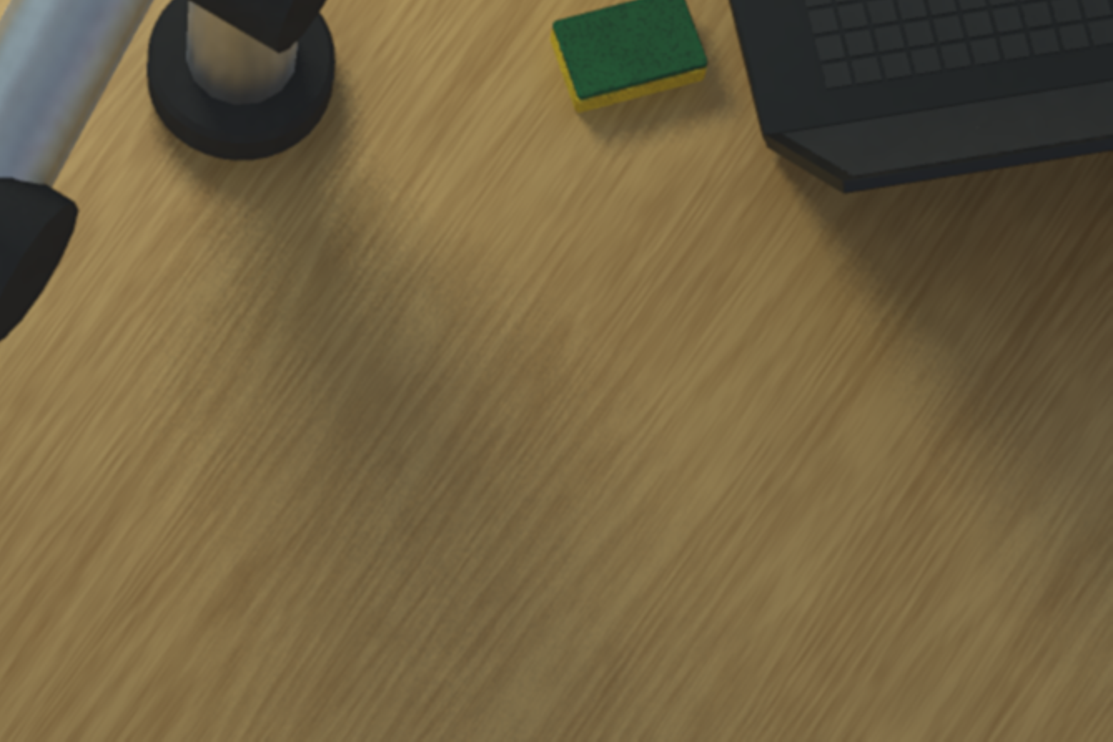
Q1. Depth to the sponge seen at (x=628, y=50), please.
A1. approx. 11.9 feet

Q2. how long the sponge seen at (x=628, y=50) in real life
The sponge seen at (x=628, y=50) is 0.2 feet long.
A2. 0.2 feet

